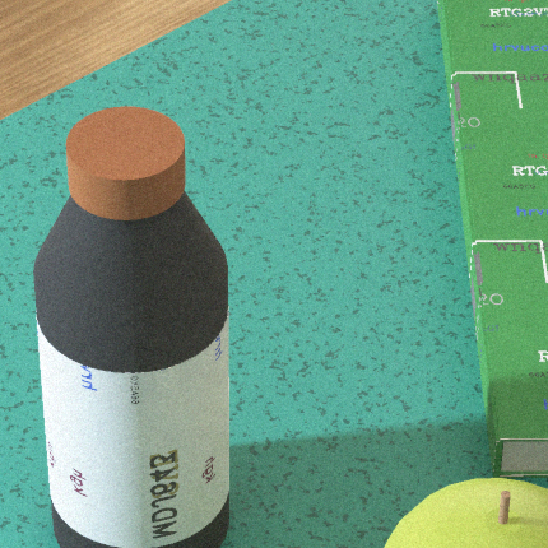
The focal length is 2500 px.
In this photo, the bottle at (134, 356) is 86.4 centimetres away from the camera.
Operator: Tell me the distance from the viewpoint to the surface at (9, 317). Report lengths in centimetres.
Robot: About 105.4 cm
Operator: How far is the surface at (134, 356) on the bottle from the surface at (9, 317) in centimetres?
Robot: About 20 cm
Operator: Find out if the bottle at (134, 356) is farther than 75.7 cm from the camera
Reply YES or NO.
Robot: YES
